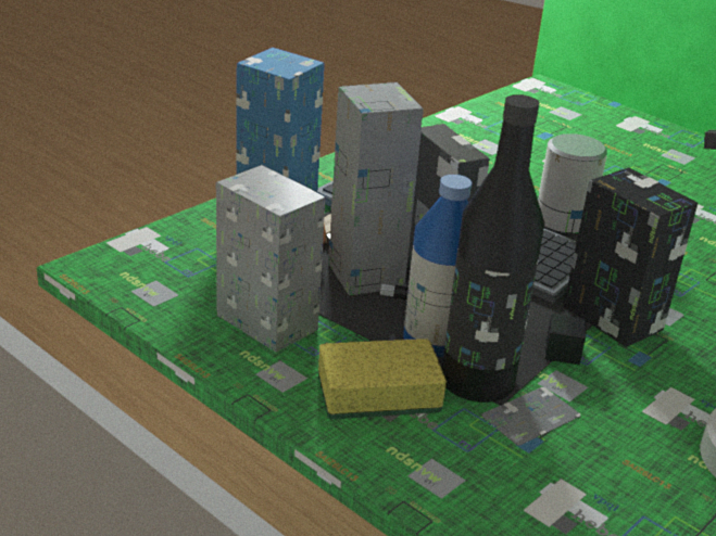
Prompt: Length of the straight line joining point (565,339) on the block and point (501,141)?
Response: 26 centimeters

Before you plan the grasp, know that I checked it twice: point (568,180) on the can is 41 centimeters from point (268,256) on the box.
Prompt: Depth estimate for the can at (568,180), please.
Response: 120.1 centimeters

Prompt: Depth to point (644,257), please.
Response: 99.7 centimeters

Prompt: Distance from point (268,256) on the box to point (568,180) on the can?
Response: 41 centimeters

